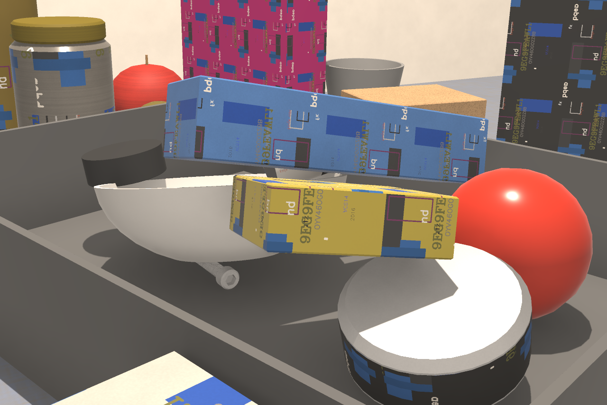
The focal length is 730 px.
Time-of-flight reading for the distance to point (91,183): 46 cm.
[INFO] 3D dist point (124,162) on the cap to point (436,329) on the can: 23.4 cm
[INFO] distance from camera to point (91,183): 46 cm
